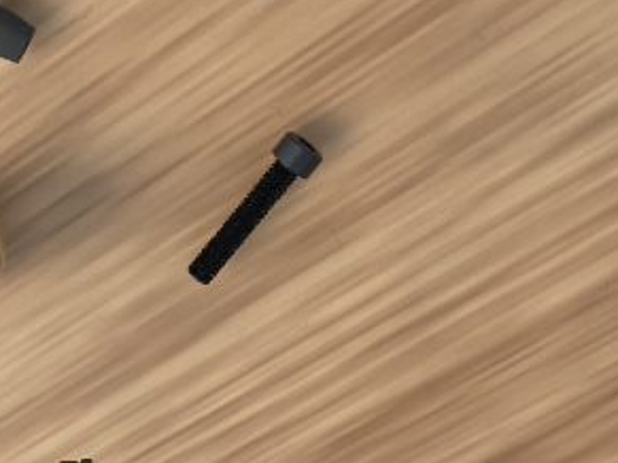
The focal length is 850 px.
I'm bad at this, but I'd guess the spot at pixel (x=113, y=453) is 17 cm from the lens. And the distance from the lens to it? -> 27 cm
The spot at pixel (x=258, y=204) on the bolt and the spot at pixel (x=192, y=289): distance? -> 4 cm
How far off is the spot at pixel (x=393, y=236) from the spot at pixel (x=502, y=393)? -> 6 cm
